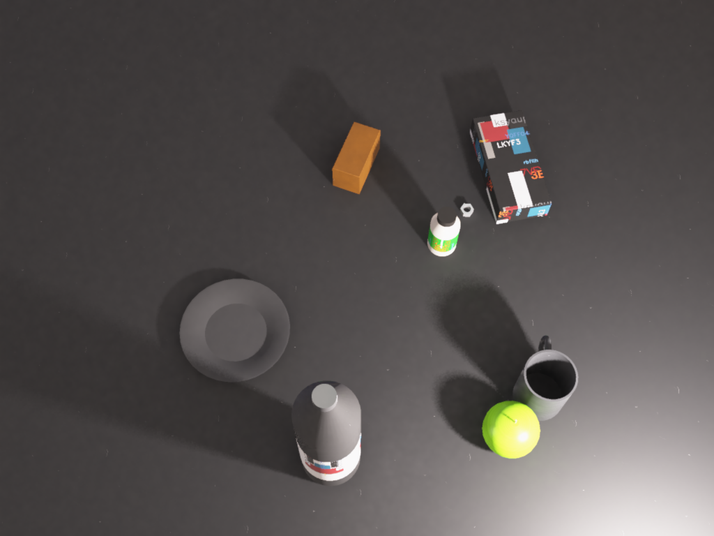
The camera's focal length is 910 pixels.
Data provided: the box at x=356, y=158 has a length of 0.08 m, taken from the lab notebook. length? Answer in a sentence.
The answer is 0.08 m.
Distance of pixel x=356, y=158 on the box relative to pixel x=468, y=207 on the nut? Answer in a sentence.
I get 0.15 m.
